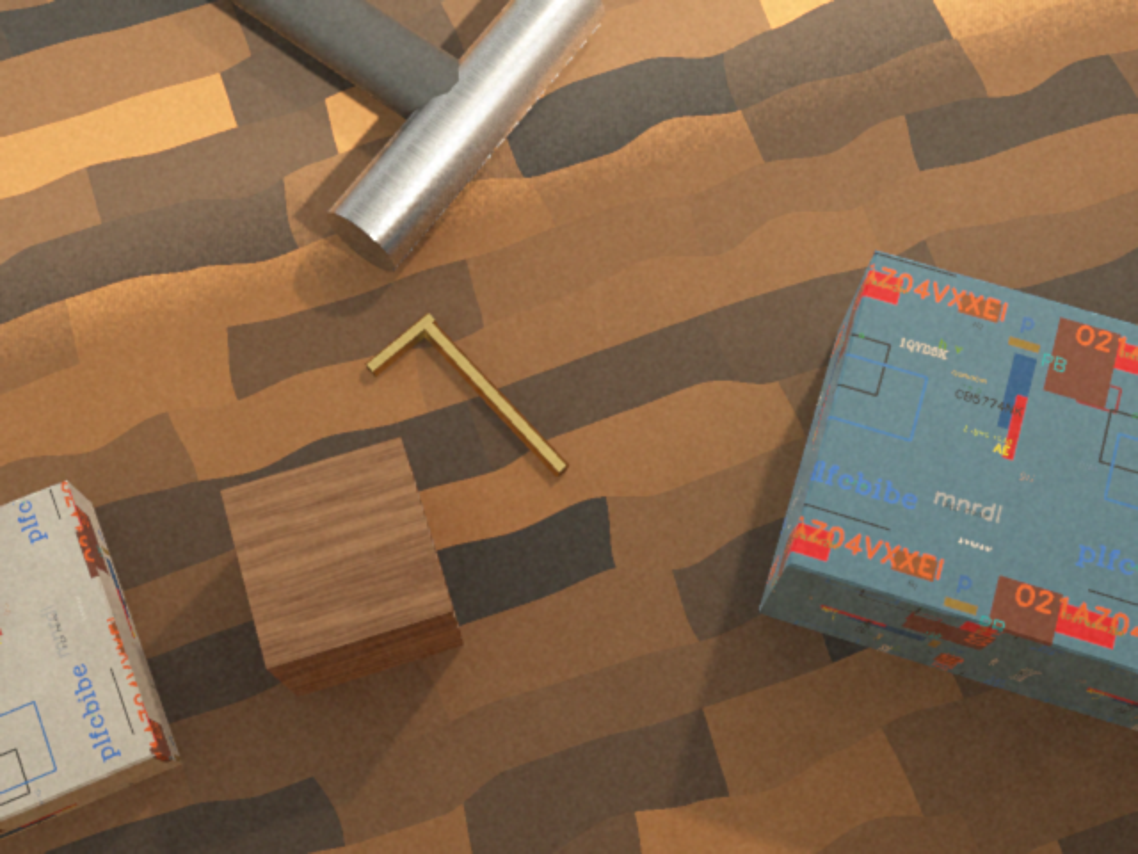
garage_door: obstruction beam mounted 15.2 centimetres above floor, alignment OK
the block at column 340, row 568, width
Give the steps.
Depth ≈ 41.4 cm
Opposite edges: (247, 597), (433, 541)
Size in the image = sqrt((433 - 247)^2 + (597 - 541)^2) = 194 px
Focal length ≈ 1570 px
Real size = depth * size in the image / focal length = 41.4 * 194 / 1570 = 5.1 cm
